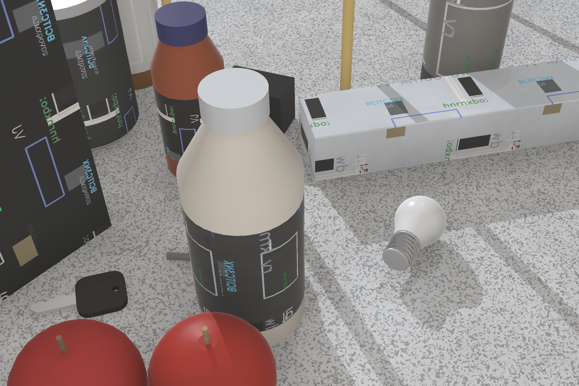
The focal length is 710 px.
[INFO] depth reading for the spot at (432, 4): 51.1 cm.
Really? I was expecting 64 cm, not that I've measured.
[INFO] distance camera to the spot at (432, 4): 51.1 cm.
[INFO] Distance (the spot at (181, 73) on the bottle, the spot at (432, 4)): 19.9 cm.
